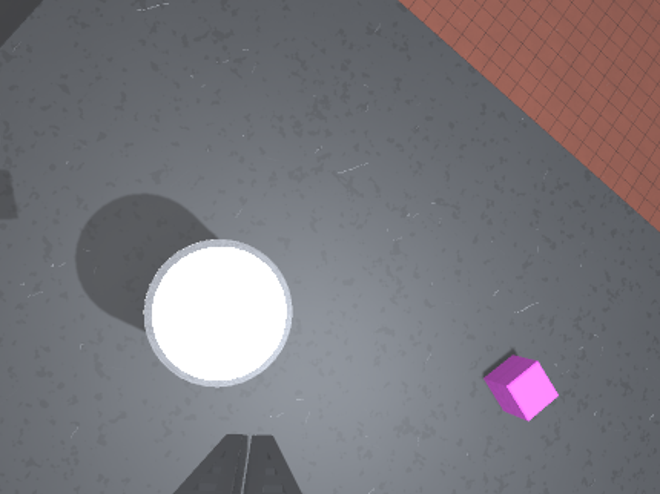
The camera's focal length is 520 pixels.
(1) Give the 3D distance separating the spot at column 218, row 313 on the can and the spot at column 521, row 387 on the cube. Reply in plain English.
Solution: That's roughly 24.8 cm.
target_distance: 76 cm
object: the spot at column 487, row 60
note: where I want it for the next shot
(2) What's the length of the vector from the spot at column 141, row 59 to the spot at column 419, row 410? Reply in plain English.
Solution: My estimate is 32.7 cm.
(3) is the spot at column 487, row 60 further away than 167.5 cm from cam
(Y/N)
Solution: N
